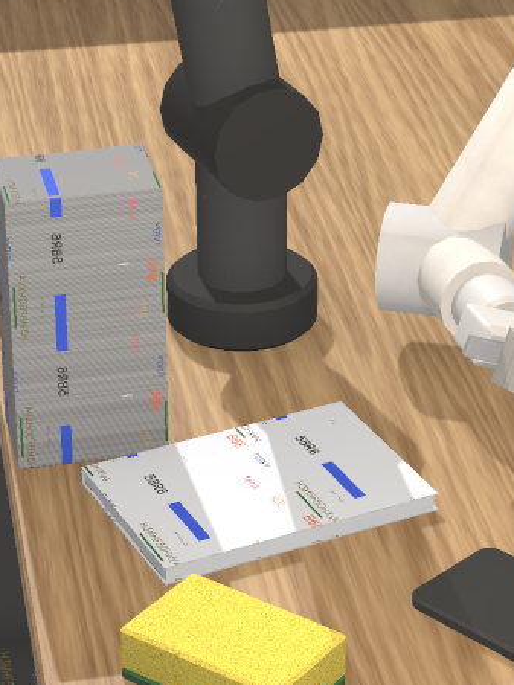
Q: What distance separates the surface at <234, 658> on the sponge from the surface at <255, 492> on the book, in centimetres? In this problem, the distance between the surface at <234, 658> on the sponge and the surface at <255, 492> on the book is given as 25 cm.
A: 25 cm
